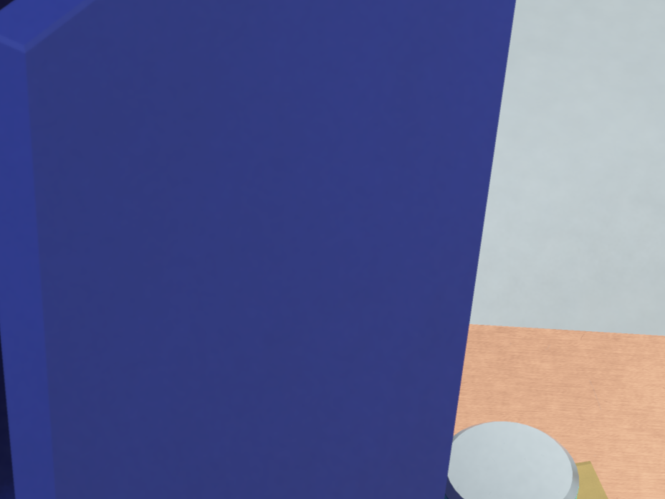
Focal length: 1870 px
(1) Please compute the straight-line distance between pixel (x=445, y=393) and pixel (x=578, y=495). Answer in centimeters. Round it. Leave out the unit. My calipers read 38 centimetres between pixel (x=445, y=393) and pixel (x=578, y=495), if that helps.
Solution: 38
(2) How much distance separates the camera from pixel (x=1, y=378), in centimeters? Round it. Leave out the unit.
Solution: 86
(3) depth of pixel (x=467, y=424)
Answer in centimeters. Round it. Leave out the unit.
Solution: 115
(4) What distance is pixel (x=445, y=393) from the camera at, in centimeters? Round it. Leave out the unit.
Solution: 75
